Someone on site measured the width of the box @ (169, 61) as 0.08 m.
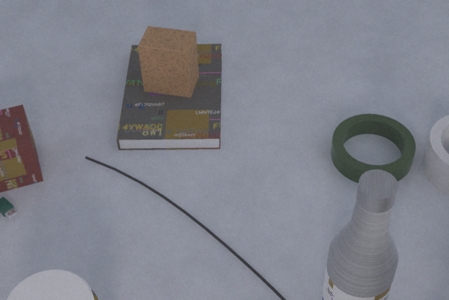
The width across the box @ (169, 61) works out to 0.08 m.
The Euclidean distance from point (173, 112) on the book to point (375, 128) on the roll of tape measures 0.26 m.
